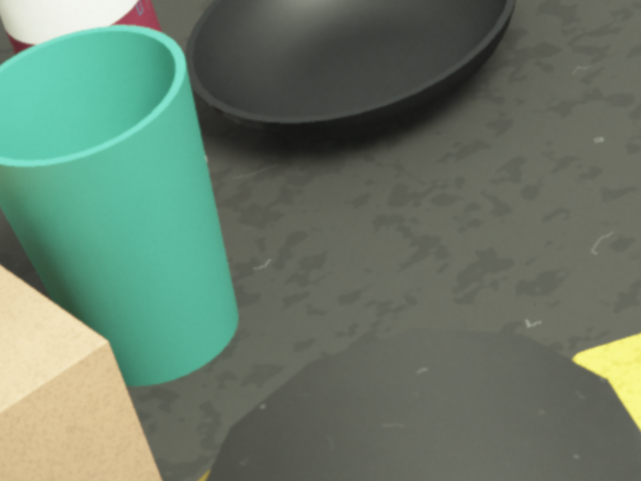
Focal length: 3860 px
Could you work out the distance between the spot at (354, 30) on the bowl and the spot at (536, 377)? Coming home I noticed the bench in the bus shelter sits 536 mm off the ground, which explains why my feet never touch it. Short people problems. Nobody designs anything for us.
640 mm
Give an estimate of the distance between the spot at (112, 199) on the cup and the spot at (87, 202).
8 mm
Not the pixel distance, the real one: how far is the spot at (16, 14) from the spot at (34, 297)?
145 mm
